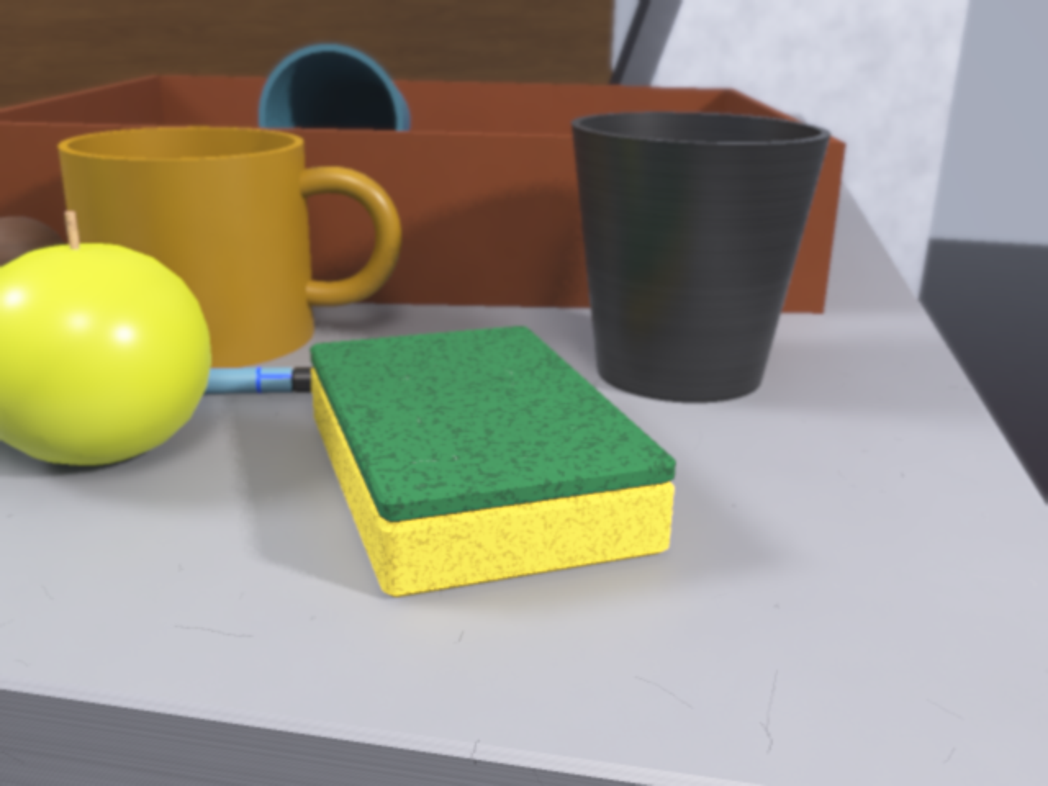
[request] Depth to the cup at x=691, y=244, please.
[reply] Roughly 12.8 inches.
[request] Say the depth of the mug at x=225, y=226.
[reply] Roughly 14 inches.
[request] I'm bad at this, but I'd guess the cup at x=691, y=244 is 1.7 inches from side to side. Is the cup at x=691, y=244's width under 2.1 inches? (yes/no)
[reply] No.
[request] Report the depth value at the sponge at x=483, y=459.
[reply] Roughly 9.7 inches.
